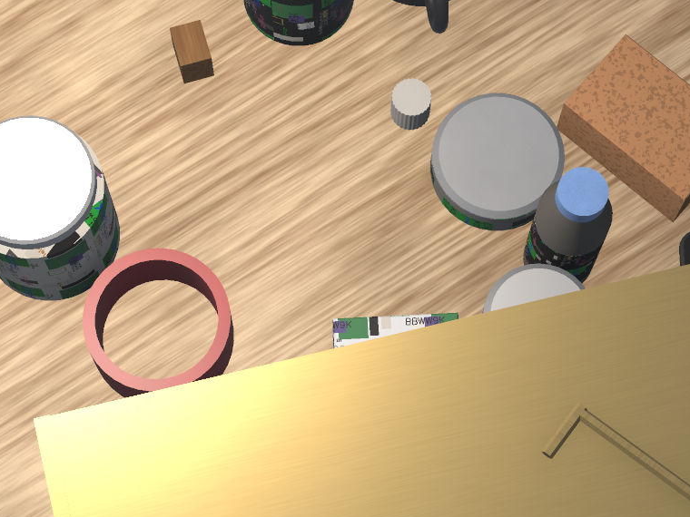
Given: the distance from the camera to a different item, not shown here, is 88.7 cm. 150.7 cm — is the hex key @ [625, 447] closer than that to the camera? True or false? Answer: True.
